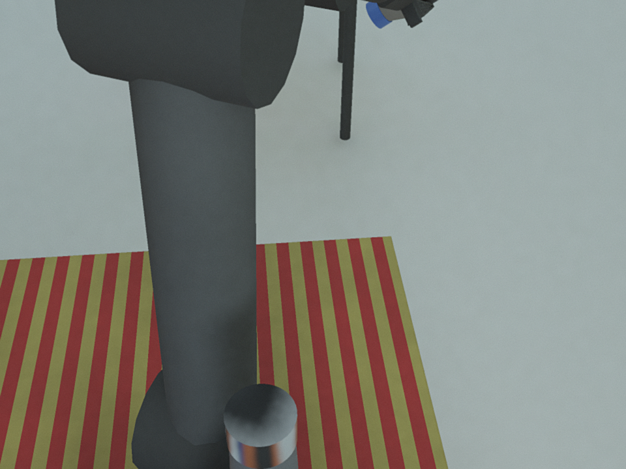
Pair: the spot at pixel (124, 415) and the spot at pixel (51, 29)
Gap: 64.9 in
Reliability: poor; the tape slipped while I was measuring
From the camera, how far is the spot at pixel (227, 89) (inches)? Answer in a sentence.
The camera is separated from the spot at pixel (227, 89) by 11.3 in.
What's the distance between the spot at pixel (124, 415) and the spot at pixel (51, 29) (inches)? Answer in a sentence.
The straight-line distance between the spot at pixel (124, 415) and the spot at pixel (51, 29) is 79.6 in.
